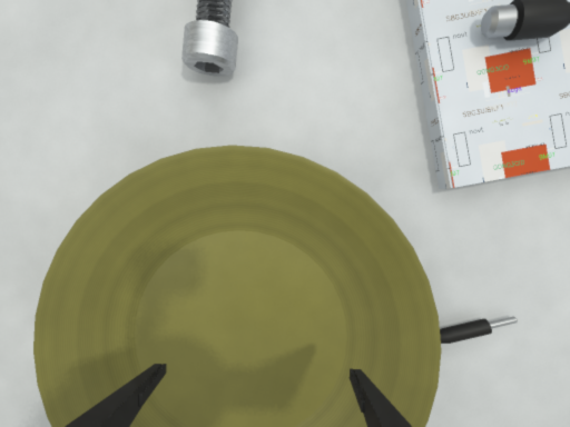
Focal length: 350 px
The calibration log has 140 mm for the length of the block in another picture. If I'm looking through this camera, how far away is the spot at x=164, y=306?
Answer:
approximately 220 mm
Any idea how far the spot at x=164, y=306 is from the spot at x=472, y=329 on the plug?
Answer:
approximately 192 mm
